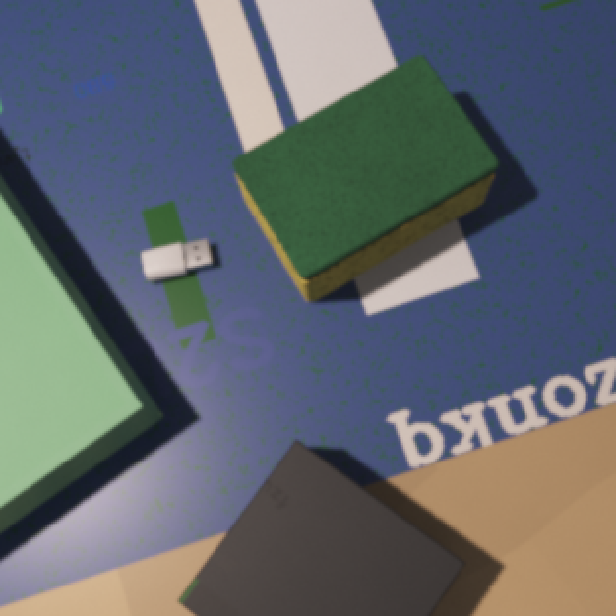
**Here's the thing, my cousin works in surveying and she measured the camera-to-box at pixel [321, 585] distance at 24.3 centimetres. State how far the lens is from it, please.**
The camera is 24.3 centimetres from the box at pixel [321, 585].

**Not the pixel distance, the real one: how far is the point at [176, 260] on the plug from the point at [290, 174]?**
6.6 centimetres

